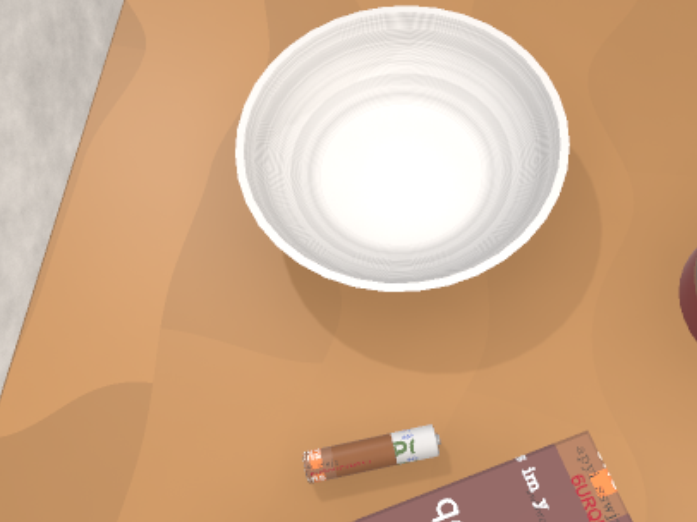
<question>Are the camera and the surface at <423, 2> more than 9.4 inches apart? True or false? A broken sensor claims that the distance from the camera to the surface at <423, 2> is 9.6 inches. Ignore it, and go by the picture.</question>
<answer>True</answer>
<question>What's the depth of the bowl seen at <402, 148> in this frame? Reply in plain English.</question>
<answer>The range from the camera to the bowl seen at <402, 148> is 11 inches.</answer>
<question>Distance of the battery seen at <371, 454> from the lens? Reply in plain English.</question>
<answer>The distance from the camera to the battery seen at <371, 454> is 9 inches.</answer>
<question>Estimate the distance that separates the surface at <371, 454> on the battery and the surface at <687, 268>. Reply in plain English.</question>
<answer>The direct distance between the surface at <371, 454> on the battery and the surface at <687, 268> works out to 5.1 inches.</answer>
